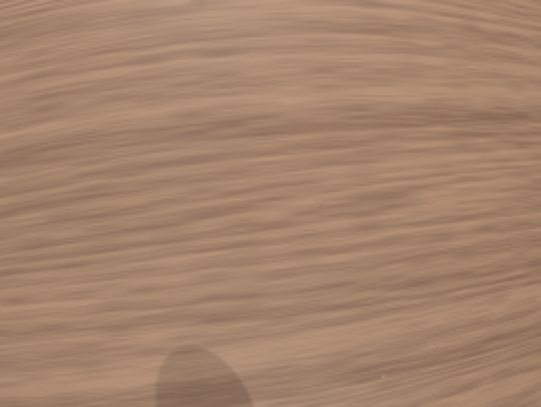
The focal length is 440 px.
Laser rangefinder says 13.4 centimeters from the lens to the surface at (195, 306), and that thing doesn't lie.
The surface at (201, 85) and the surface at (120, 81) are 2.4 centimeters apart.
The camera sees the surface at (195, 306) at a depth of 13.4 centimeters.
